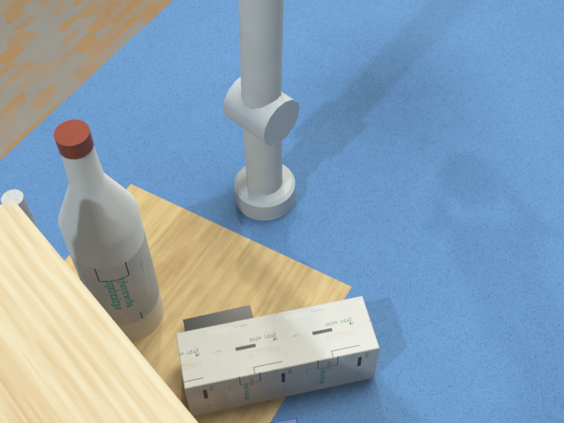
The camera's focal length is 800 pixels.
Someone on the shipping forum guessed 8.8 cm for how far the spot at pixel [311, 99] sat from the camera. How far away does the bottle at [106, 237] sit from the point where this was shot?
I'd say 73.7 cm.
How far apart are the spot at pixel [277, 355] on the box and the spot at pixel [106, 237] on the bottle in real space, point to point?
20.7 cm
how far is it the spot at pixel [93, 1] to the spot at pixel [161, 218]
Roughly 171.7 cm in a straight line.
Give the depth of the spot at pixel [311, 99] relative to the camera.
111.2 cm, roughly.
